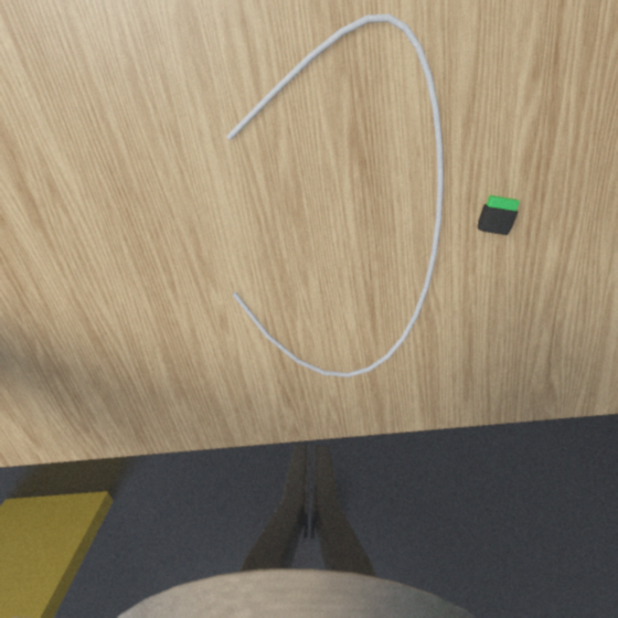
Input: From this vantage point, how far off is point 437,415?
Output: 17.5 inches
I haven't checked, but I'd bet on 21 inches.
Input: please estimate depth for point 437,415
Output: 17.5 inches
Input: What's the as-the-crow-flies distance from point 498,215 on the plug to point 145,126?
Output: 10.9 inches
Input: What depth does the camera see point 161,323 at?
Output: 16 inches
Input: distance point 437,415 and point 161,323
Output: 11.5 inches
